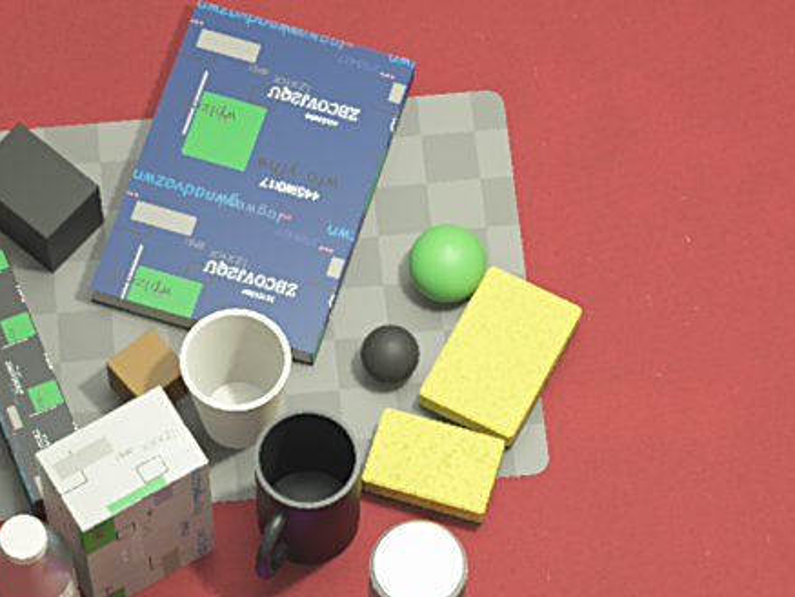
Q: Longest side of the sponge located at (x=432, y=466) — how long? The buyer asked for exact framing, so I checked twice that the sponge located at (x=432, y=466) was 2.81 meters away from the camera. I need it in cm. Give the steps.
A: Depth ≈ 281.0 cm (as stated)
Edge pixels: (372, 449), (494, 484)
Span in the image = √((494 - 372)² + (484 - 449)²) = 127 px
Focal length ≈ 3590 px
Real span = depth × span in the image / focal length = 281.0 × 127 / 3590 = 9.9 cm
